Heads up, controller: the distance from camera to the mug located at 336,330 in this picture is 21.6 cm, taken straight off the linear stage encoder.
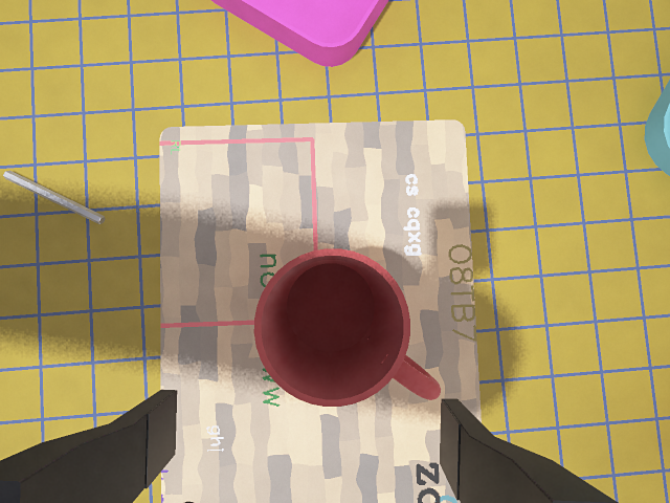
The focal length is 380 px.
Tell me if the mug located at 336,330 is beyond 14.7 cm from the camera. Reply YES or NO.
YES.
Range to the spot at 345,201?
22.4 cm.
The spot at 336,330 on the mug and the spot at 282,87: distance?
14.6 cm.
